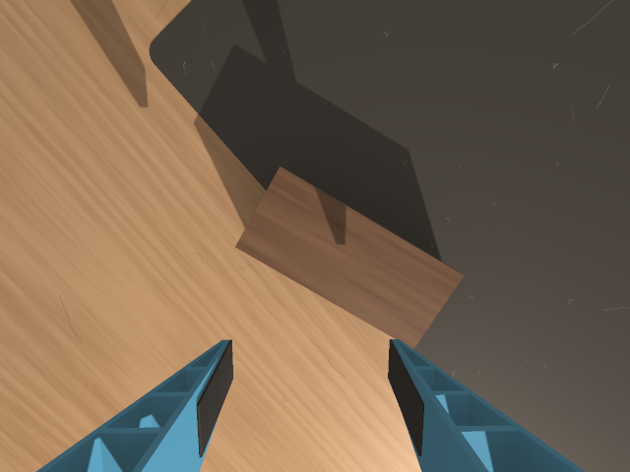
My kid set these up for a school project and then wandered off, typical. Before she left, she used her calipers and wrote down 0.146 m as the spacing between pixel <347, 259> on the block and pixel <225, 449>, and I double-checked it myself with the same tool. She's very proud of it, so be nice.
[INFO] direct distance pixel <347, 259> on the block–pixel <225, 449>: 0.146 m
